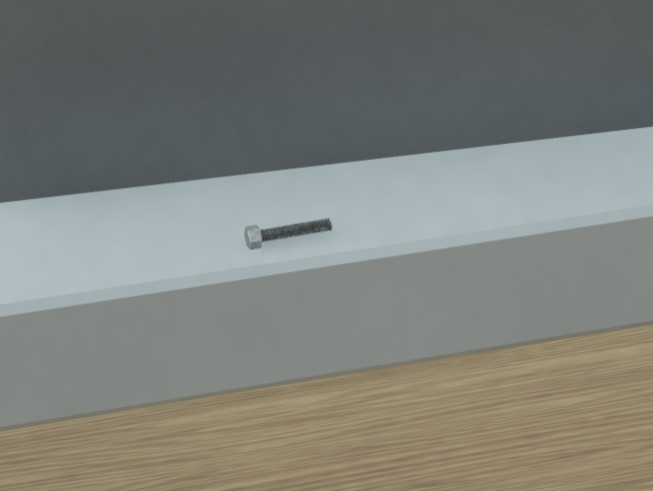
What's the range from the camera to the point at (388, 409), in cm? 202.3 cm
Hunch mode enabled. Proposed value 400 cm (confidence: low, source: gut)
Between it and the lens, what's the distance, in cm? 202.3 cm
